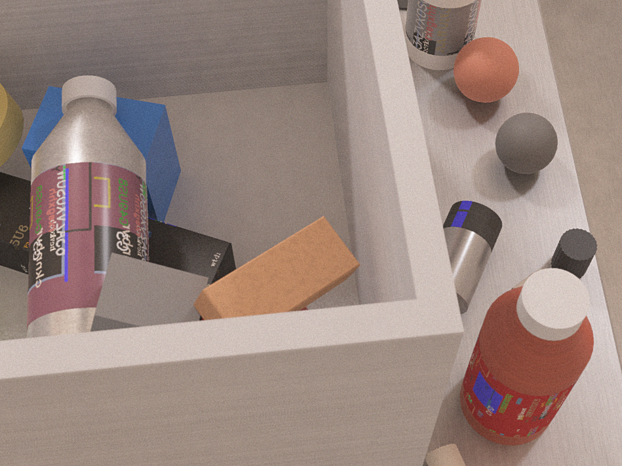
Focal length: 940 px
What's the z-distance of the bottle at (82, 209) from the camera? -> 470 mm
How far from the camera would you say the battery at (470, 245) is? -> 547 mm
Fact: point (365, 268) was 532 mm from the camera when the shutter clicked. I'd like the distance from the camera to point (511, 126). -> 625 mm
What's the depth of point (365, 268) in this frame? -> 532 mm
